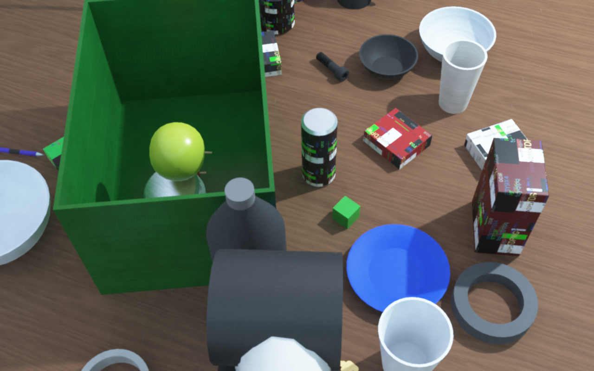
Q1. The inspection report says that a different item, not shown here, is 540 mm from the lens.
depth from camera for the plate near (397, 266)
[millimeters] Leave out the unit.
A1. 974

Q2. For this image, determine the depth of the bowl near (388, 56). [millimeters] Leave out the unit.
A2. 1228

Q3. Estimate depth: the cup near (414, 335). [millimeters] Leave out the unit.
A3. 890

